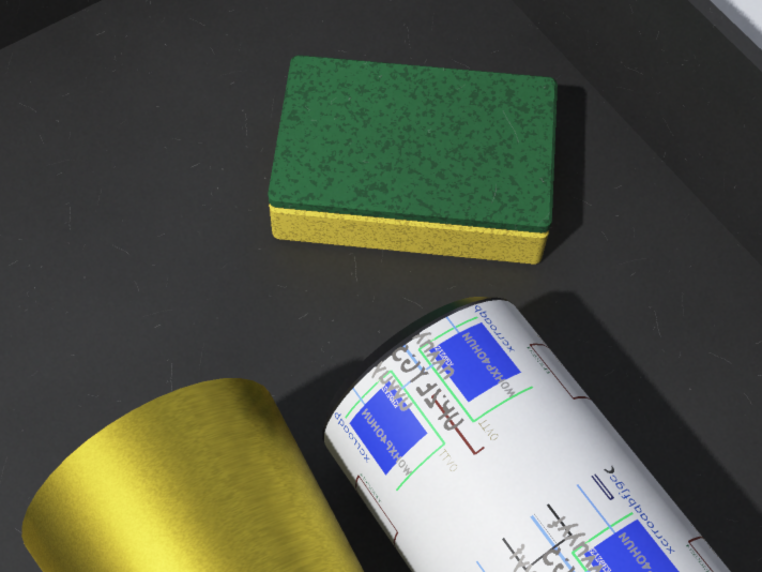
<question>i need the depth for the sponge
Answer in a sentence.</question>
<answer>The scene depth at the sponge is 406mm.</answer>
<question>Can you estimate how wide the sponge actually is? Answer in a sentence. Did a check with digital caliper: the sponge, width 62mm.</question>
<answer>Measured across, the sponge comes to 62mm.</answer>
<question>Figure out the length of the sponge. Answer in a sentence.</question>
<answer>Along its longest axis, the sponge measures 88mm.</answer>
